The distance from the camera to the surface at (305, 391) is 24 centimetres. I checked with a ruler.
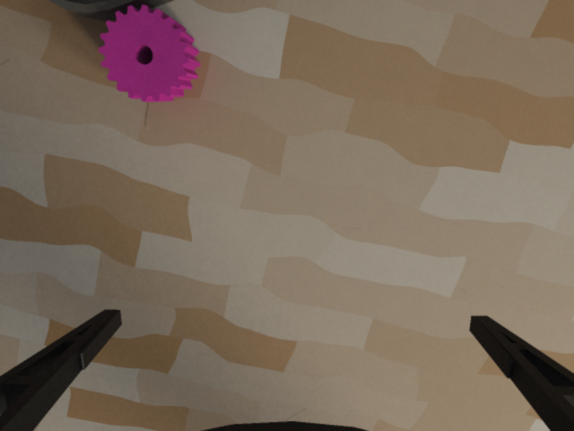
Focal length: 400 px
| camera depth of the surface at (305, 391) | 24 centimetres |
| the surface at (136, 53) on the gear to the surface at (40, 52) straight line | 5.6 centimetres |
